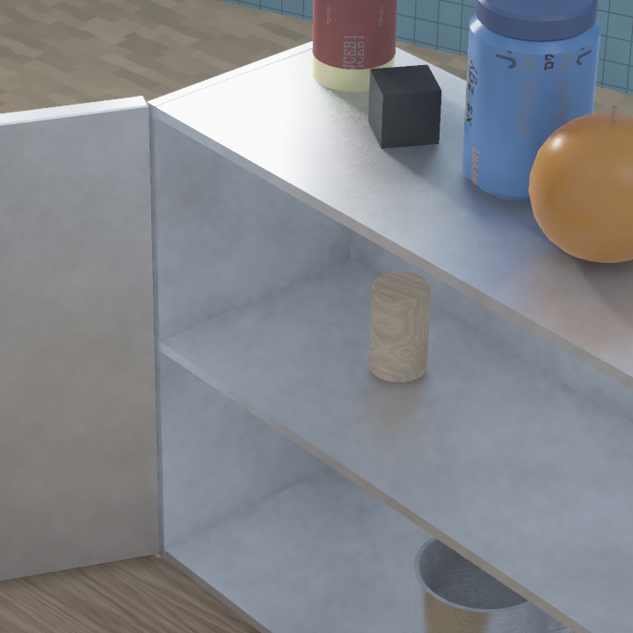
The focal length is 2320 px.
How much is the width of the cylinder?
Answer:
approx. 0.04 meters
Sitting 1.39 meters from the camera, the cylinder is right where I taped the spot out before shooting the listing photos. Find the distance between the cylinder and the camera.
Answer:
1.39 meters
